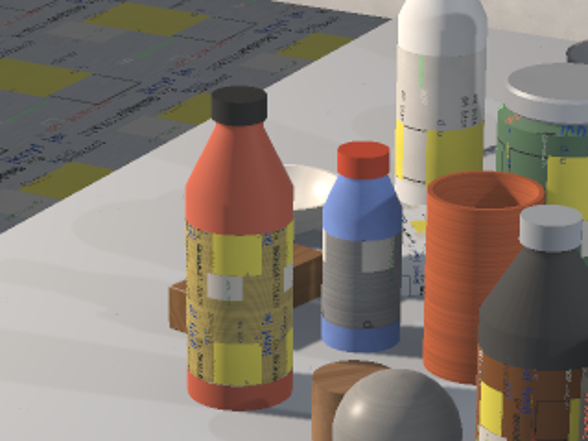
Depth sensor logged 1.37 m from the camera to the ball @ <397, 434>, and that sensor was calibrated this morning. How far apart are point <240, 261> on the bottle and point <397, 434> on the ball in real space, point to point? I get 0.16 m.
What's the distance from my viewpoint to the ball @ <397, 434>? Using the given value, 1.37 m.
